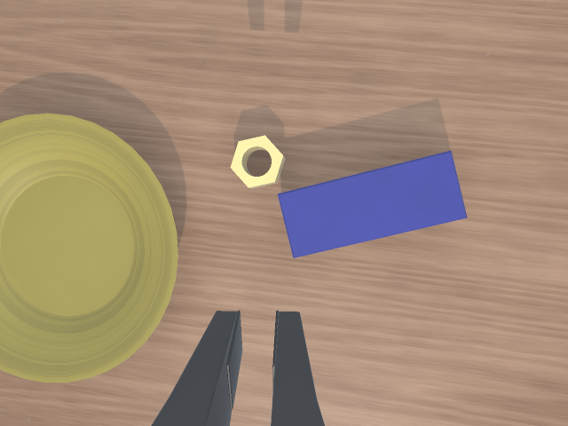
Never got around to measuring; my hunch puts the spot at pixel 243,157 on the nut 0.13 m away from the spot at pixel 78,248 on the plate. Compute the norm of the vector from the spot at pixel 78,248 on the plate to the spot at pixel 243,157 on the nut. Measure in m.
Roughly 0.11 m
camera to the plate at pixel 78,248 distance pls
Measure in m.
Roughly 0.22 m
